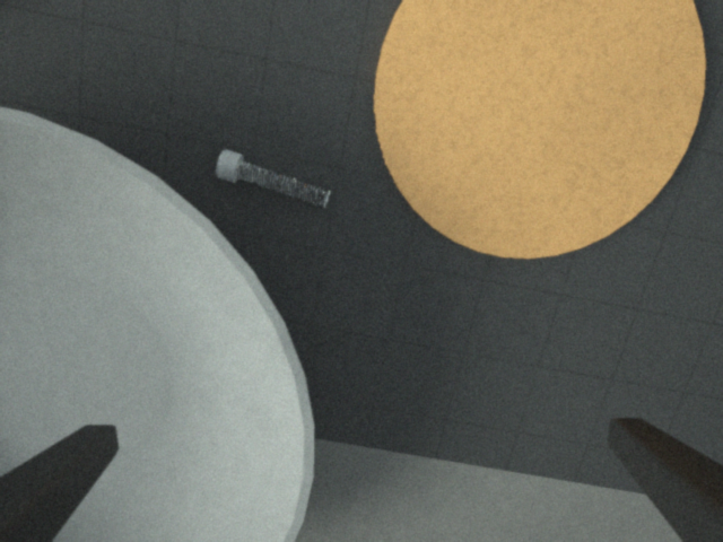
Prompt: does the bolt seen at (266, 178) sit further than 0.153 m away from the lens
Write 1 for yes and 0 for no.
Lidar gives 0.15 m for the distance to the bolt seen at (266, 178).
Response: 0

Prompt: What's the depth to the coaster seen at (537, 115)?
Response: 0.148 m from the camera.

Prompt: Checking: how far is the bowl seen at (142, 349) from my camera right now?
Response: 0.168 m from the camera.

